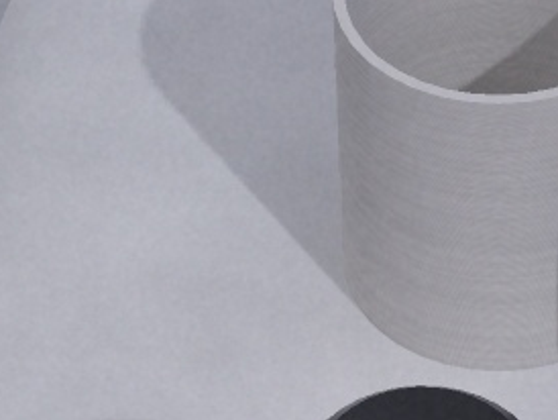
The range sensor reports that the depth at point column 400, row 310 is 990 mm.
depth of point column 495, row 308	977 mm
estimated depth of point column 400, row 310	990 mm
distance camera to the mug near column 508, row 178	946 mm
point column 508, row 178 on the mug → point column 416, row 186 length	23 mm
